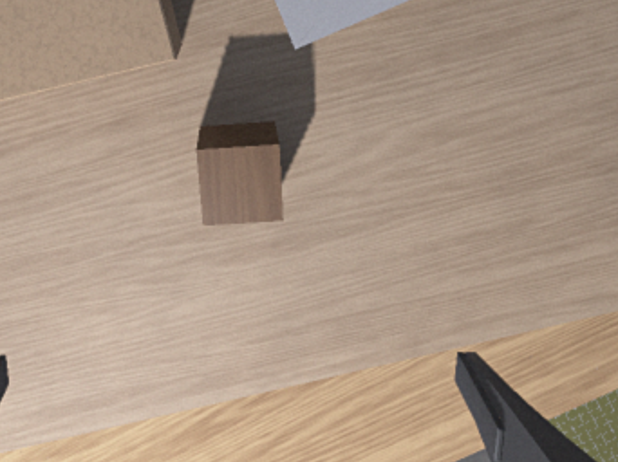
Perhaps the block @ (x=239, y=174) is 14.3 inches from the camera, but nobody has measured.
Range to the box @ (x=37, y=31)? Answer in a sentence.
In camera coordinates, the box @ (x=37, y=31) has a depth of 10.5 inches.
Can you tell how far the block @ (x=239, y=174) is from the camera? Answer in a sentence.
Relative to the camera, the block @ (x=239, y=174) sits at a depth of 11.8 inches.
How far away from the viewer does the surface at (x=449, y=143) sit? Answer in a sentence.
In camera coordinates, the surface at (x=449, y=143) has a depth of 13.4 inches.
